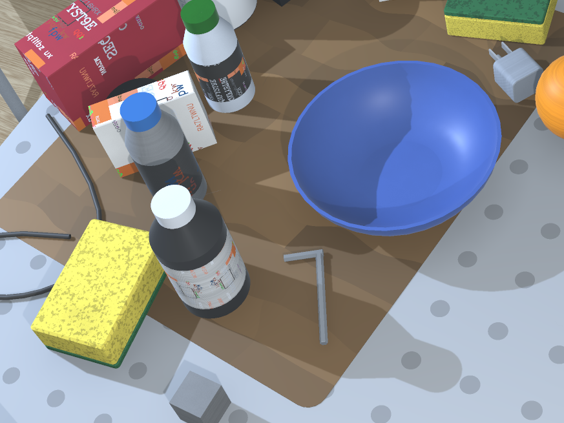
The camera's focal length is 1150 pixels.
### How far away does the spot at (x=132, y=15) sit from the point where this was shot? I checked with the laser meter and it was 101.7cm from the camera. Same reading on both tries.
The camera is 101.7cm from the spot at (x=132, y=15).

